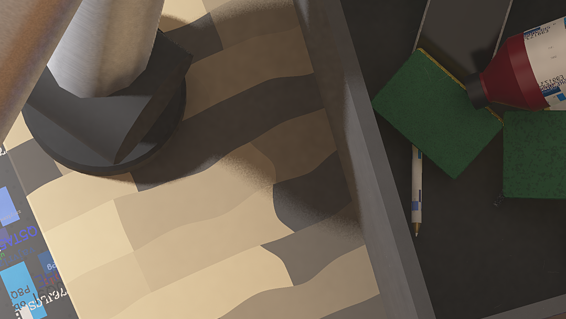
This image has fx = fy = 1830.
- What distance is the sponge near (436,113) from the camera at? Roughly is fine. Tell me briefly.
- It's roughly 154 centimetres from the lens.
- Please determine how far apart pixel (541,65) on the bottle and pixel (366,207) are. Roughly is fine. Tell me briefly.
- It's about 18 centimetres.
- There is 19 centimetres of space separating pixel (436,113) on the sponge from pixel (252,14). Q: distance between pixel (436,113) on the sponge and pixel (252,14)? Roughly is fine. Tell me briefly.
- 19 centimetres
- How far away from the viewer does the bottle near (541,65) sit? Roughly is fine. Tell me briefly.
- Depth: 149 centimetres.
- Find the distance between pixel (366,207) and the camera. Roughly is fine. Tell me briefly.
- Depth: 150 centimetres.
